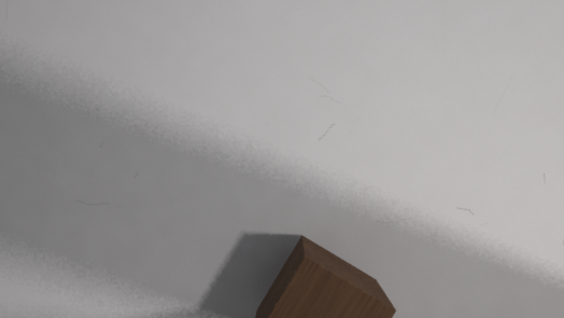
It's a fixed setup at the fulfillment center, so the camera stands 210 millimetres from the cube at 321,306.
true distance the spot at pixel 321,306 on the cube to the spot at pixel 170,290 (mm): 101
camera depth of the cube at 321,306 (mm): 210
